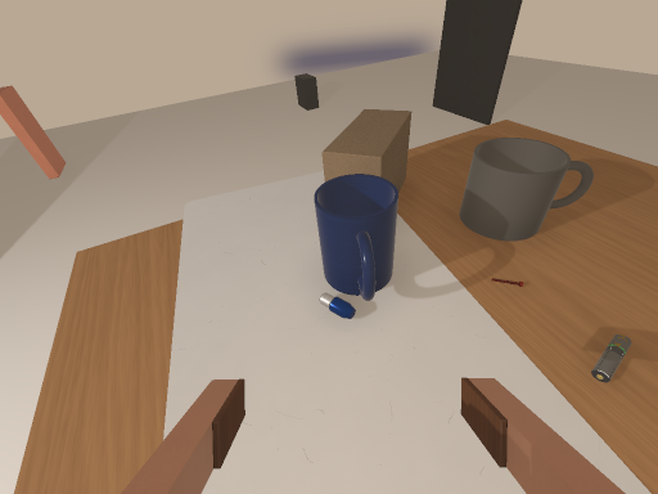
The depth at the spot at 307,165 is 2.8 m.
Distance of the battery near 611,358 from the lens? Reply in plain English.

The depth is 0.274 m.

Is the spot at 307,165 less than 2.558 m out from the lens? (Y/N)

N

